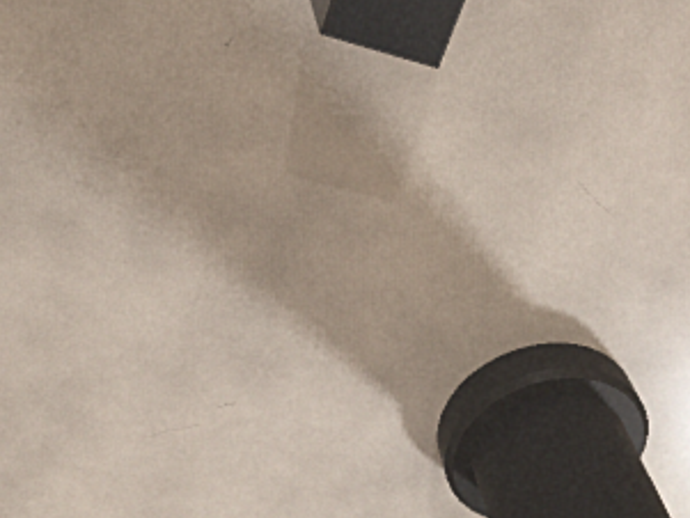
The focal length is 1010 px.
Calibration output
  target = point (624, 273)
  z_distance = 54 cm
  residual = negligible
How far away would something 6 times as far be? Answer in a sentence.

Going by the figure you gave, it's 324 cm.

